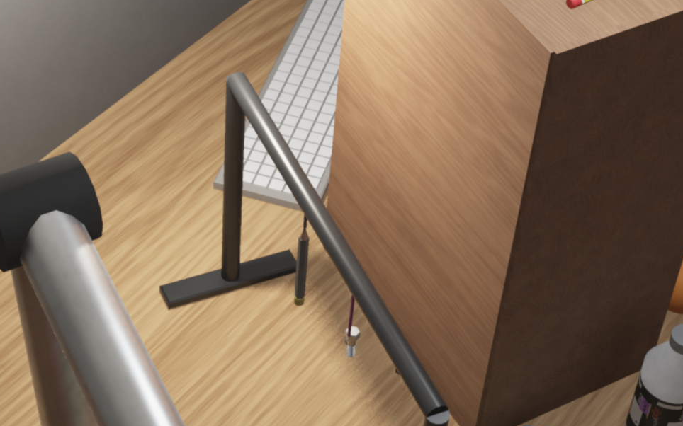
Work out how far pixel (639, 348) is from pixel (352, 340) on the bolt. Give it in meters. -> 0.4 m
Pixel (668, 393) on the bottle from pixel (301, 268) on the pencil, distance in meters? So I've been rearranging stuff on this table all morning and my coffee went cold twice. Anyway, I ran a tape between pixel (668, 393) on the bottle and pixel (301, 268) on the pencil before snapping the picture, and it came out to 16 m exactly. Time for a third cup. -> Roughly 0.4 m. The 16 m figure must have the wrong number or unit.
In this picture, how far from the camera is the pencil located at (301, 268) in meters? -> 1.68 m
